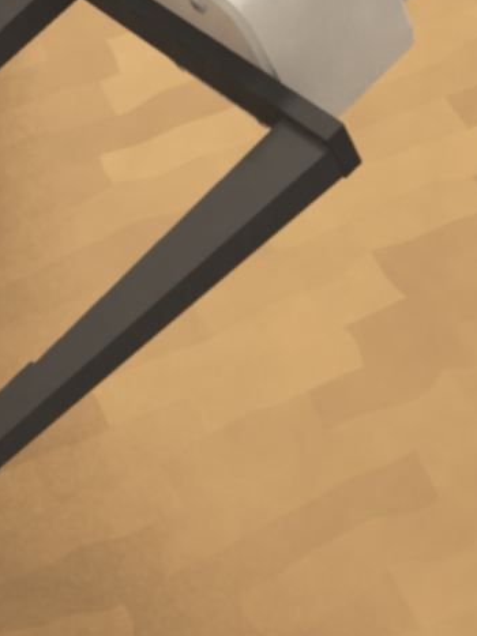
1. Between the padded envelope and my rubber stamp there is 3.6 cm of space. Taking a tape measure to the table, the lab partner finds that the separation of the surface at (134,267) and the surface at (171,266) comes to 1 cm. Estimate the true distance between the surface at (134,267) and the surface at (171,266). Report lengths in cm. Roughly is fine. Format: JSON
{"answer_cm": 1}
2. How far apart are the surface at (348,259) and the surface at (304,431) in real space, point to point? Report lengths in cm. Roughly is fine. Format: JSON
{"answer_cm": 10}
